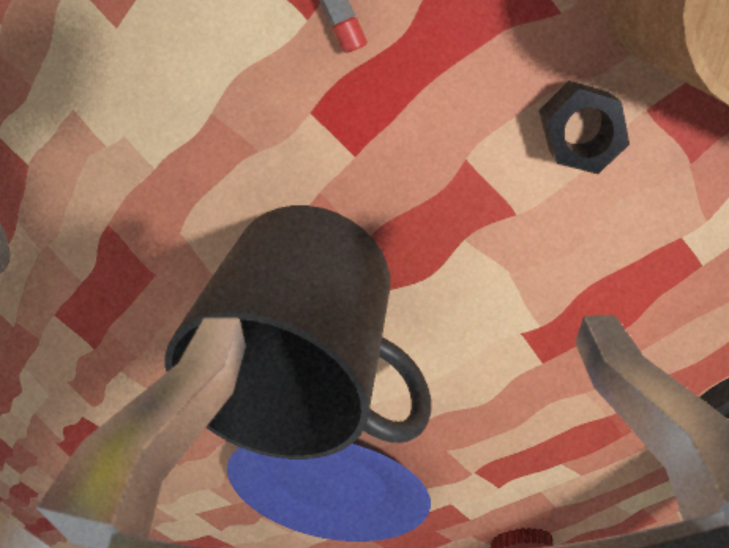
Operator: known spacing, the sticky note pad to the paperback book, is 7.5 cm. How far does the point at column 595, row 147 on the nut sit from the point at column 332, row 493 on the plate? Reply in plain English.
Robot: Looks like 31.4 cm.
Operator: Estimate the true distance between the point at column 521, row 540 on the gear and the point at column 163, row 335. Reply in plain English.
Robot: Around 33.1 cm.
